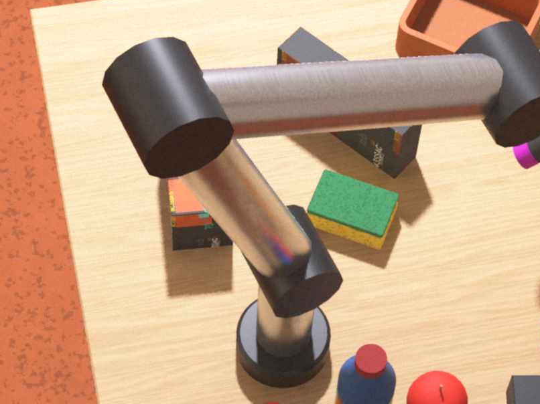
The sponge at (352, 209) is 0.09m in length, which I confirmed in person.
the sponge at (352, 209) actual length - 0.09m.
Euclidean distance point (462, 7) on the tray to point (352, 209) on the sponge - 0.33m.
